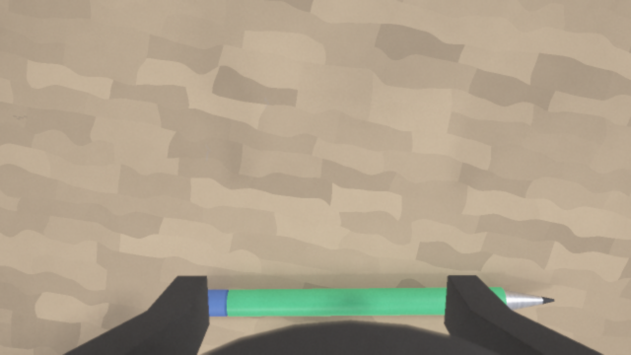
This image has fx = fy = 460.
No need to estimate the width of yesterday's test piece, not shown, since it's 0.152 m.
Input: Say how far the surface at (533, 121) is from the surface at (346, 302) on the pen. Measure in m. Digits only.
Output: 0.094
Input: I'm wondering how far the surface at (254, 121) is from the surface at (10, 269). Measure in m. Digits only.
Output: 0.115
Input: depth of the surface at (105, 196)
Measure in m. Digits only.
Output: 0.174
